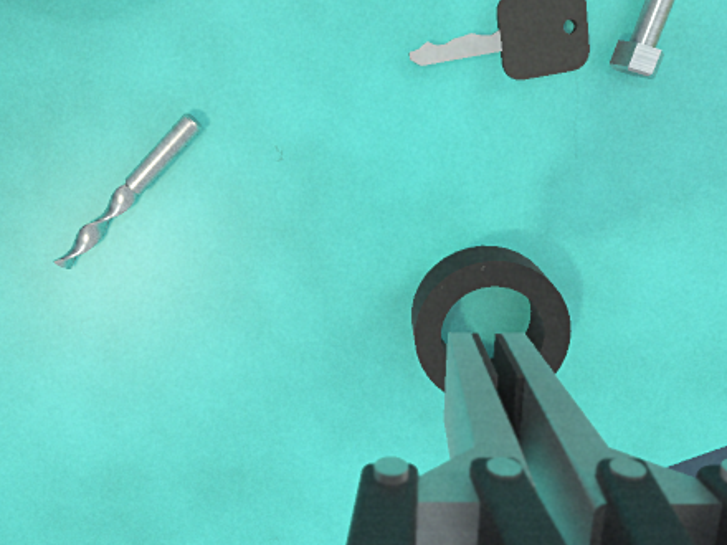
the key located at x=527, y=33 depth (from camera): 8 inches
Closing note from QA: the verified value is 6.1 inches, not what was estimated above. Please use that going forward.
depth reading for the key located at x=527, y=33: 6.1 inches
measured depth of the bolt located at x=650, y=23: 5.9 inches
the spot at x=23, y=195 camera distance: 6.7 inches
